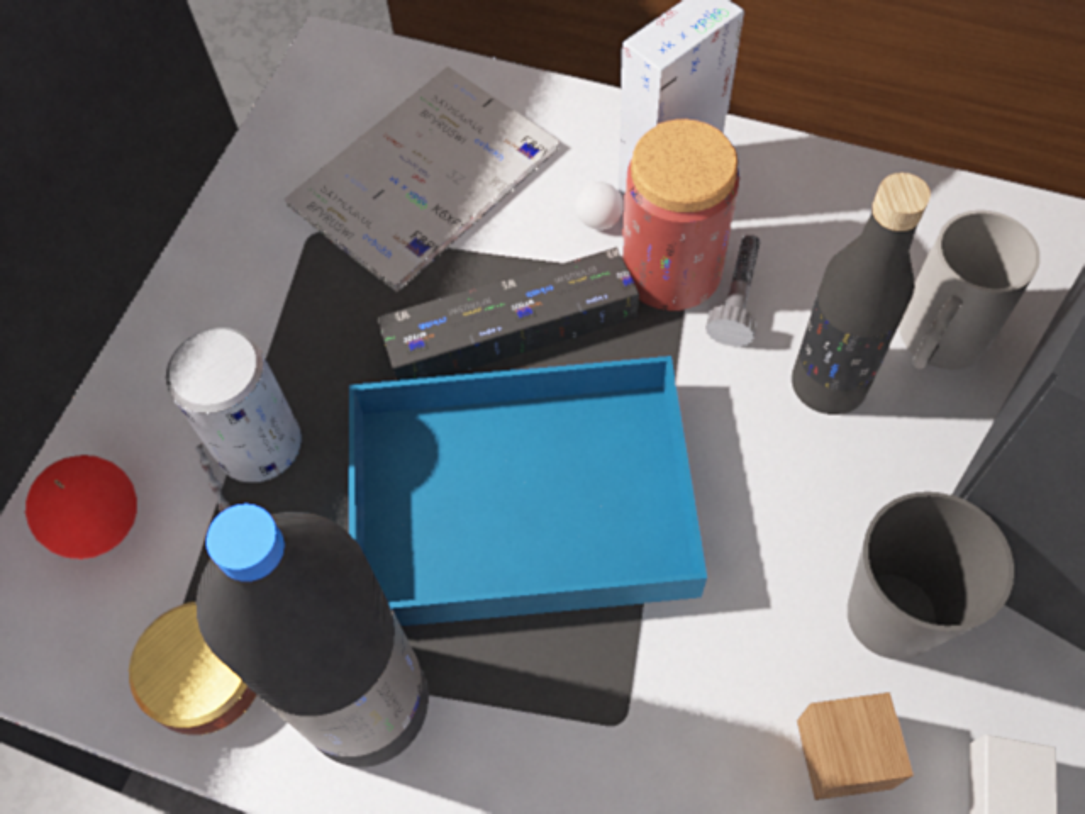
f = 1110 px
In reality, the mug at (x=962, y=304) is 6.8 cm wide.
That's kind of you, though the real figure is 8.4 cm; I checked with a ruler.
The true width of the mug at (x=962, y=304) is 8.4 cm.
